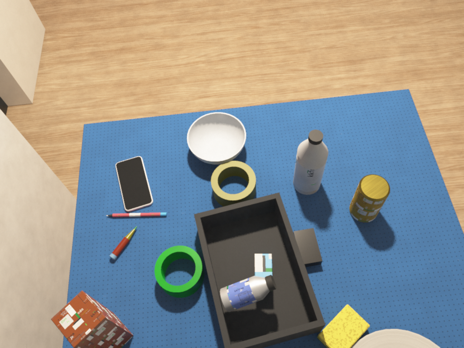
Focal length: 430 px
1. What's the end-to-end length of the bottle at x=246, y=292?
11.1 centimeters
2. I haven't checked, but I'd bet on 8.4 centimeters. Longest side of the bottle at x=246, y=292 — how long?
11.1 centimeters
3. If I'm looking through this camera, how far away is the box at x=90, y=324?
75.1 centimeters
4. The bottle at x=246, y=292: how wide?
4.8 centimeters
